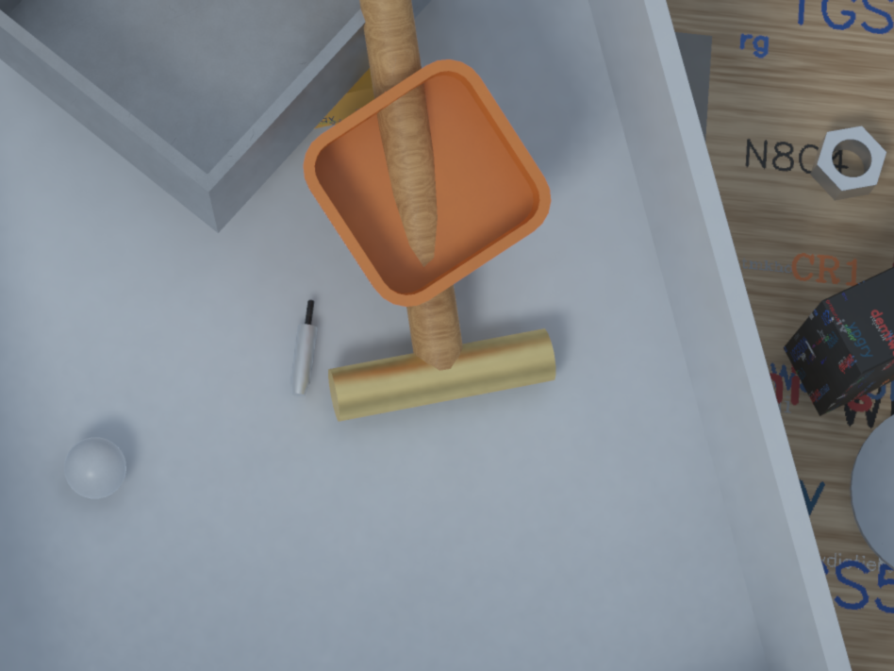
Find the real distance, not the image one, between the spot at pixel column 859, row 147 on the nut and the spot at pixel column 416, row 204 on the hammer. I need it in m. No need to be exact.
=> I'd say 0.25 metres.
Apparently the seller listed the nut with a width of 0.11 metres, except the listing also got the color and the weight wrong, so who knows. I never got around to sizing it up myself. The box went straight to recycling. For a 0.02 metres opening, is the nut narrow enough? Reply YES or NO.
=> NO
